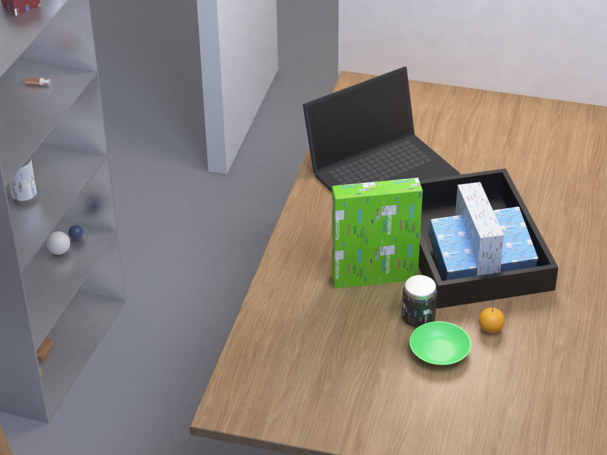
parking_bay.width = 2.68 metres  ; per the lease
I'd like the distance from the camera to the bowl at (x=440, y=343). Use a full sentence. The camera depth at the bowl at (x=440, y=343) is 3.27 metres.
